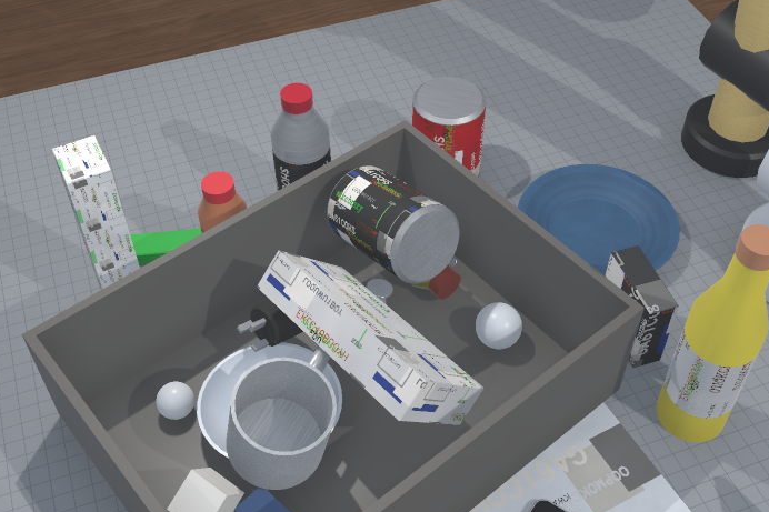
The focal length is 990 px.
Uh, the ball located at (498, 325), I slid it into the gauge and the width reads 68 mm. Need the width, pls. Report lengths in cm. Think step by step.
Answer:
Real span = 6.8 cm (as stated)
There's nothing to calculate: the width is 6.8 cm.
